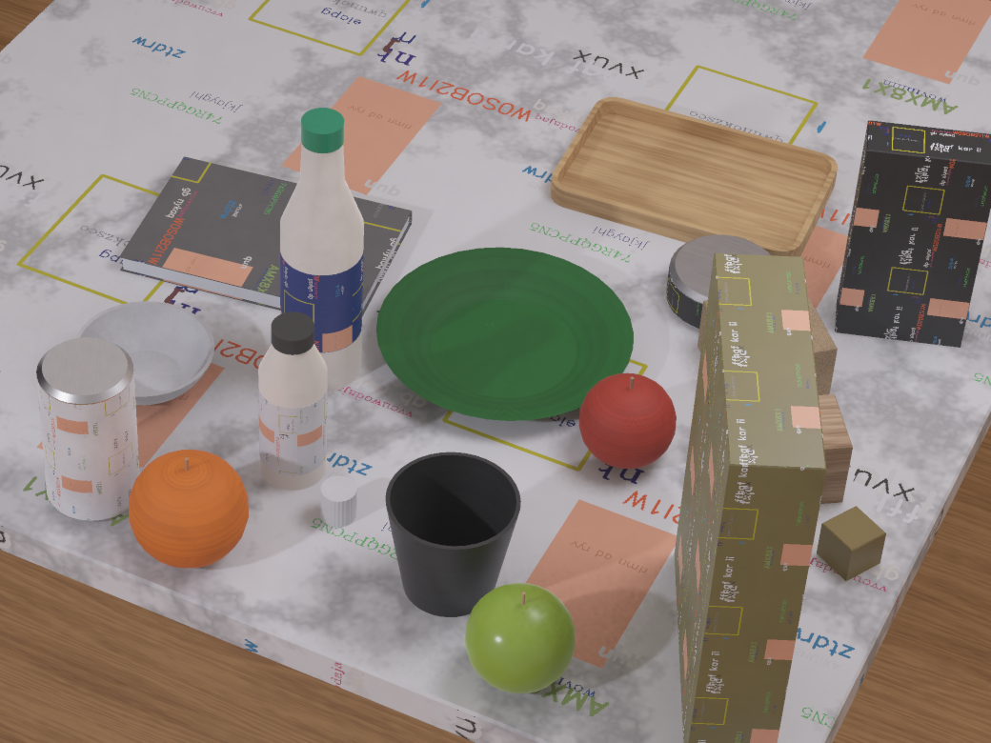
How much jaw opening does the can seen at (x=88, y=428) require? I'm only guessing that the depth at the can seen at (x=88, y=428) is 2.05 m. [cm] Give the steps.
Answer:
Depth ≈ 189.4 cm
Edges: (41, 432), (136, 426)
Span in the image = √((136 − 41)² + (432 − 426)²) = 95 px
Focal length ≈ 2760 px
Actual span = depth × span in the image / focal length = 189.4 × 95 / 2760 = 6.5 cm
